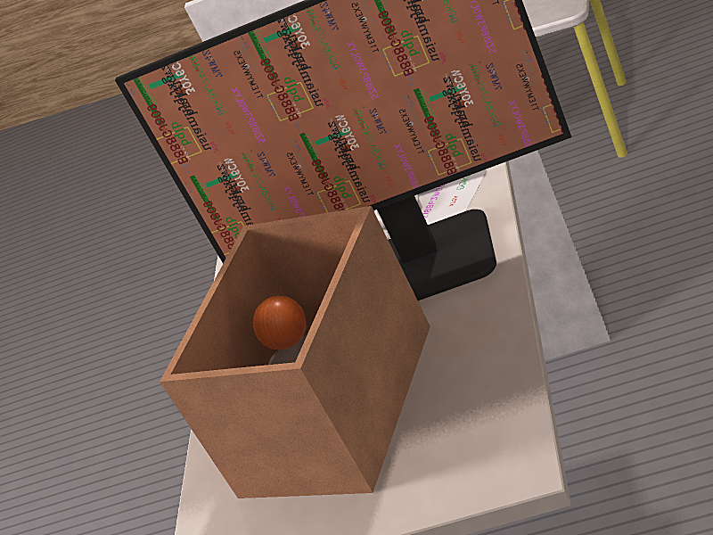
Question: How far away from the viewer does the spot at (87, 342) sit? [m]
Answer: 3.89 metres.

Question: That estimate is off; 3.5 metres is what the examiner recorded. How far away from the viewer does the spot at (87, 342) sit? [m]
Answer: 3.5 metres.

